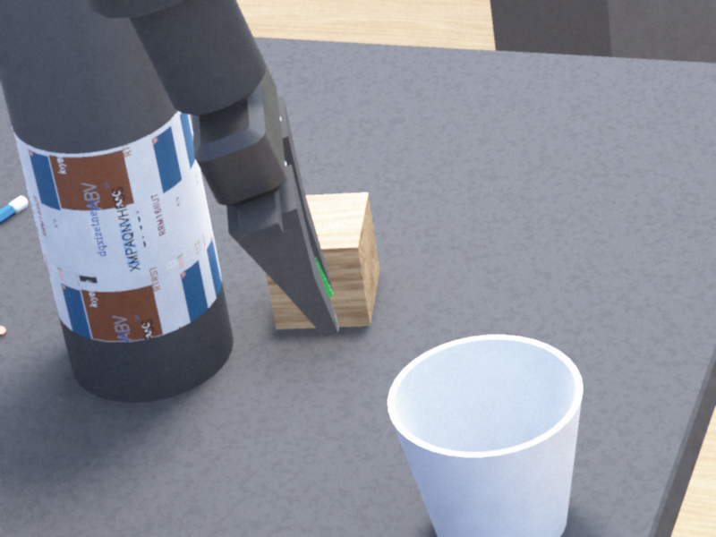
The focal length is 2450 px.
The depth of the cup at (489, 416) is 117.6 cm.
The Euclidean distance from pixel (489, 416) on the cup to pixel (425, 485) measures 6.6 cm.
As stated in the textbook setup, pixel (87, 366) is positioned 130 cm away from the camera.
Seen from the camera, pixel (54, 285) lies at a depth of 128.5 cm.
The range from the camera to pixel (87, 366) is 130 cm.
